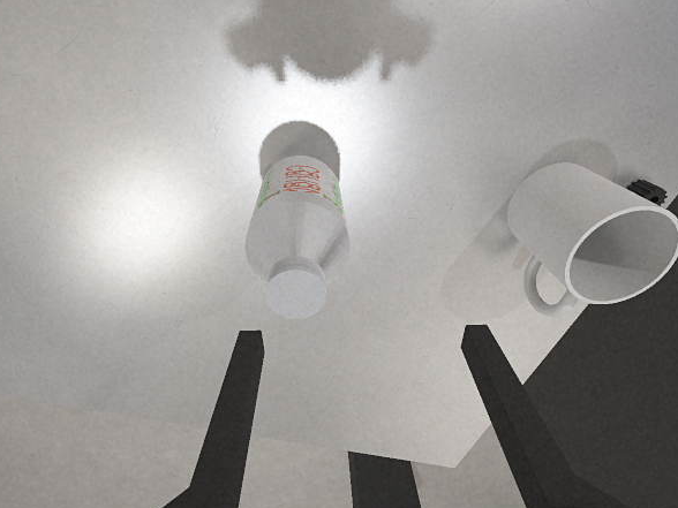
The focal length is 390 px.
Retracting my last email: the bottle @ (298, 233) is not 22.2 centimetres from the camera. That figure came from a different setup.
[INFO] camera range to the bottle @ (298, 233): 20.7 centimetres
